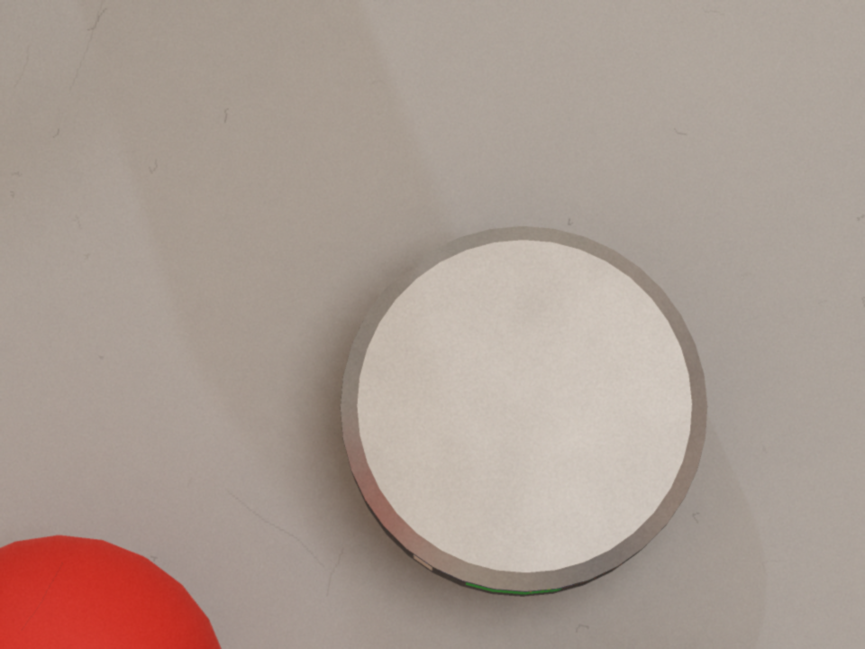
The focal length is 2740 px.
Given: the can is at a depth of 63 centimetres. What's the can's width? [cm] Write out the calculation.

Distance ≈ 63.0 cm (from the question)
Endpoints: (392, 540), (652, 280)
Apparent size = √((652 − 392)² + (540 − 280)²) = 368 px
Actual size = distance × apparent size / focal length = 63.0 × 368 / 2740 = 8.5 cm
